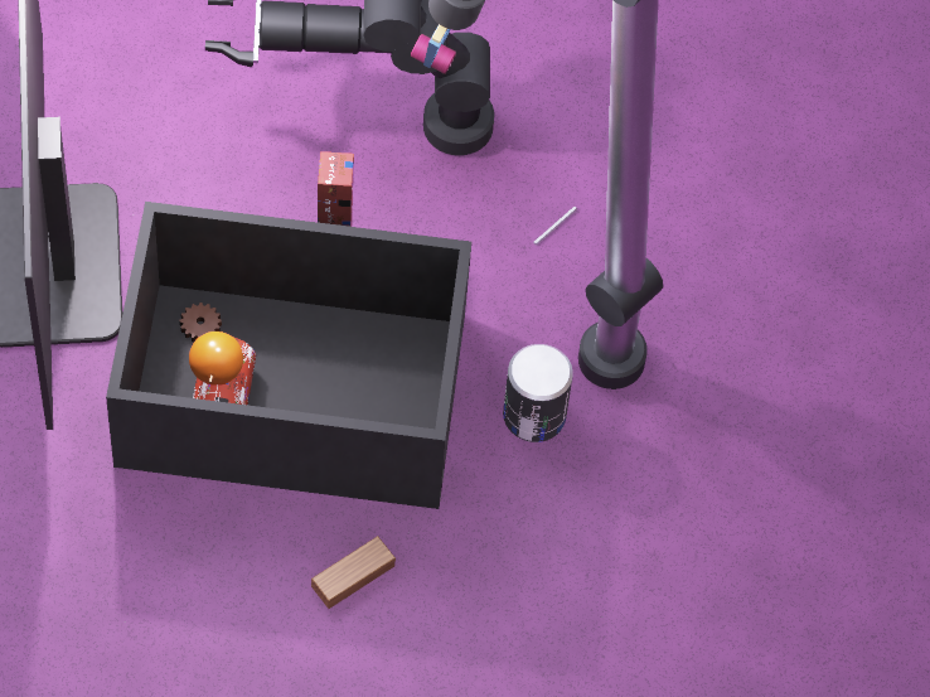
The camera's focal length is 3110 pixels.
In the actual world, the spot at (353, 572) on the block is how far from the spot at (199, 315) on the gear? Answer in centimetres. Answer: 39 centimetres
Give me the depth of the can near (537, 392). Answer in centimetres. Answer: 353 centimetres
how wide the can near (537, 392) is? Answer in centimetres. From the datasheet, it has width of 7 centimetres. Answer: 7 centimetres
